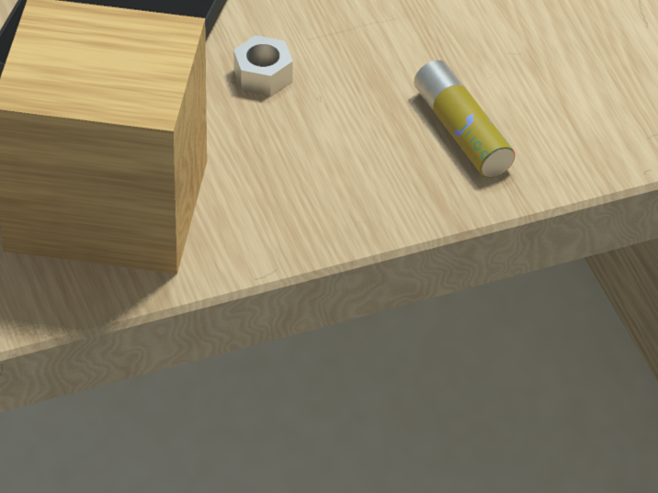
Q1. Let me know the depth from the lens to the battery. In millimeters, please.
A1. Around 1034 mm

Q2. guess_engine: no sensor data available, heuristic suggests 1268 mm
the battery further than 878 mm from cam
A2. Yes

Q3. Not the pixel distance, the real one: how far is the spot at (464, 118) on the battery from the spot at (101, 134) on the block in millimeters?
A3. Around 146 mm

